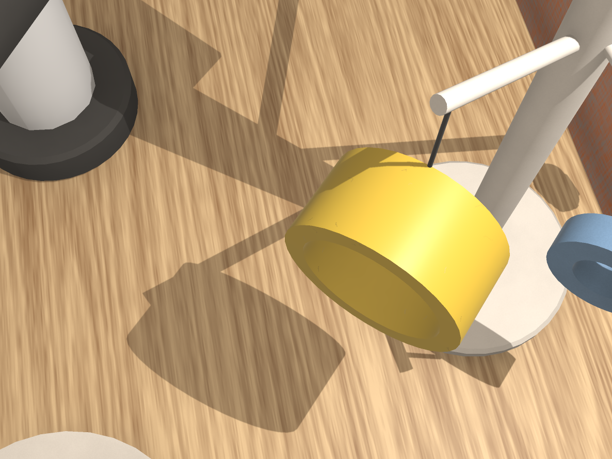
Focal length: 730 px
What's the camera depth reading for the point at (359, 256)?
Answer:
roughly 39.1 cm
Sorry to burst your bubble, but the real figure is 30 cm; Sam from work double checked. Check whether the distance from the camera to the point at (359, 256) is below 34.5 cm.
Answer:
yes
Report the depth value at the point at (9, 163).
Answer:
roughly 43.5 cm
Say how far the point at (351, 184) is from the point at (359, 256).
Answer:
roughly 5.6 cm
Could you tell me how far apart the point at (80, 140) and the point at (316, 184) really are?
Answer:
roughly 14.4 cm
